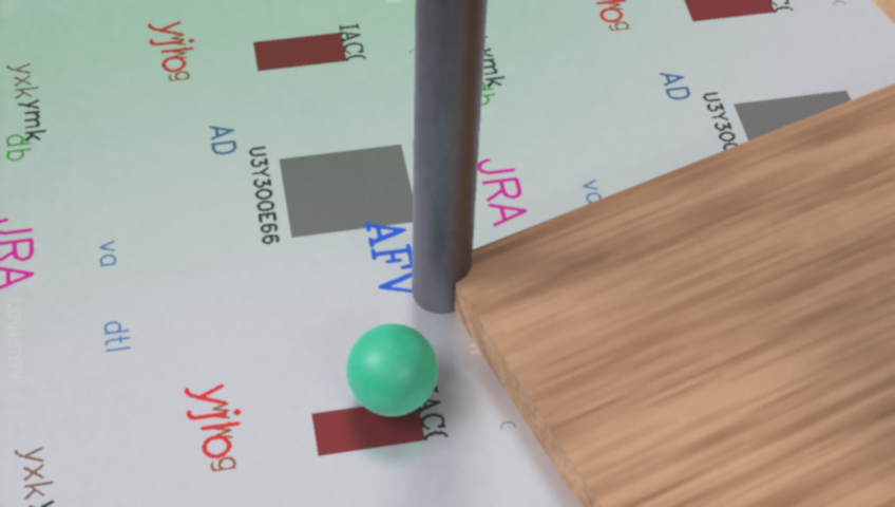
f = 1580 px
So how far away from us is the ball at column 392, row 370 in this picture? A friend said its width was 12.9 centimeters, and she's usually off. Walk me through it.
True span ≈ 2.9 cm
Edge pixels: (346, 369), (437, 369)
Span in the image = 437 − 346 = 91 px
Distance = focal length × true span ÷ span in the image = 1580 × 2.9 ÷ 91 = 50.4 cm
